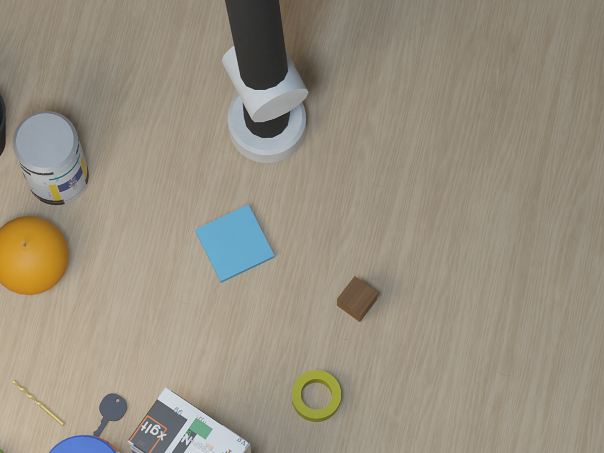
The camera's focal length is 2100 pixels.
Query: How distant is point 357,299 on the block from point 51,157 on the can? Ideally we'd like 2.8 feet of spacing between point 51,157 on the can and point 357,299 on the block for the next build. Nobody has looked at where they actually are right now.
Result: 1.1 feet
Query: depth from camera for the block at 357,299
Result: 7.1 feet
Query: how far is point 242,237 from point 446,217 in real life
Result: 0.7 feet
